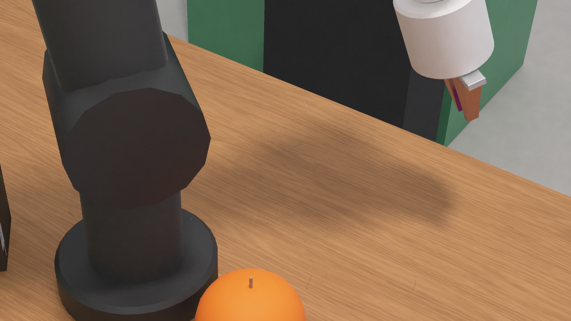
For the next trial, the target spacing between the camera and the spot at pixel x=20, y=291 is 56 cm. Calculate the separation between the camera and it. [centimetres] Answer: 75 cm
